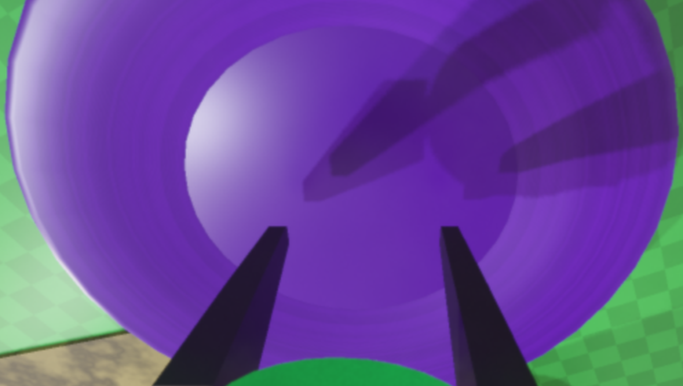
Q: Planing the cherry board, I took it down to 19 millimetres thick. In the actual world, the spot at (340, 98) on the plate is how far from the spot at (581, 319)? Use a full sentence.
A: The distance from the spot at (340, 98) on the plate to the spot at (581, 319) is 147 millimetres.
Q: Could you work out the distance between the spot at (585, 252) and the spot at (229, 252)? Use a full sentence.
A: From the spot at (585, 252) to the spot at (229, 252) it is 160 millimetres.
